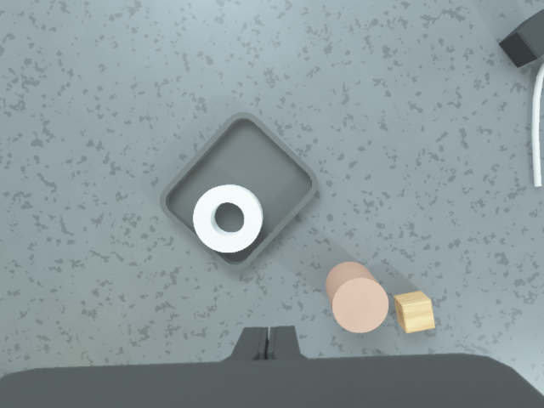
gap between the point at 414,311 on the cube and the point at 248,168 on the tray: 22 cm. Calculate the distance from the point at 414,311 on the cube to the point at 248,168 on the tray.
22 cm
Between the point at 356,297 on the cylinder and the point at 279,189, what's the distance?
13.1 cm
